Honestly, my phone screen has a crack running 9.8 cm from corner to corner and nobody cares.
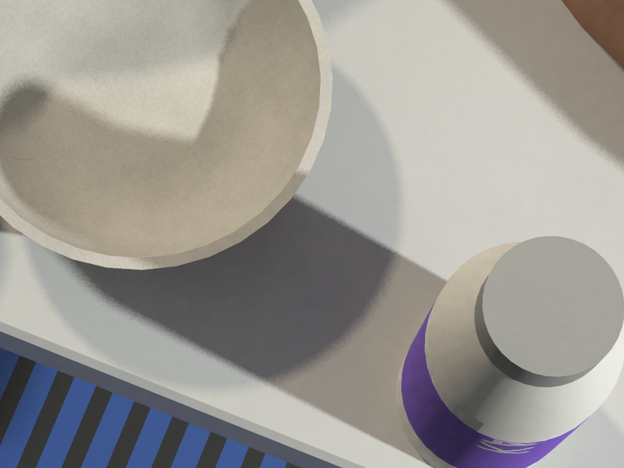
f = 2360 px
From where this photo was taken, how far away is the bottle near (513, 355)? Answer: about 48.9 cm
